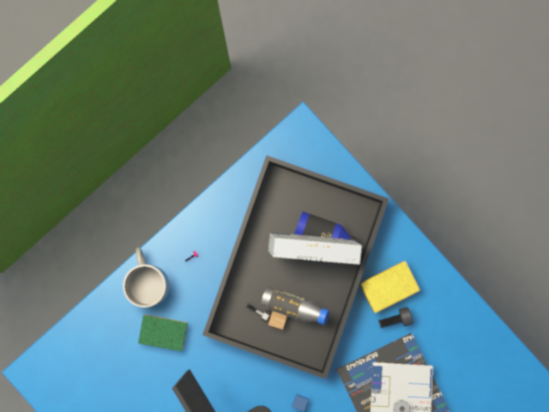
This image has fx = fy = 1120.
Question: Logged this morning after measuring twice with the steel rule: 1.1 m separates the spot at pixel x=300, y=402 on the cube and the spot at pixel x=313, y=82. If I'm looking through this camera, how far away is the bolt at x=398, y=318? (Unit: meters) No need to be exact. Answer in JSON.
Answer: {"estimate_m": 2.2}

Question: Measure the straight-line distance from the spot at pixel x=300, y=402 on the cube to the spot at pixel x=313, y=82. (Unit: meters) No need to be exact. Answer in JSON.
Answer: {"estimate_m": 1.1}

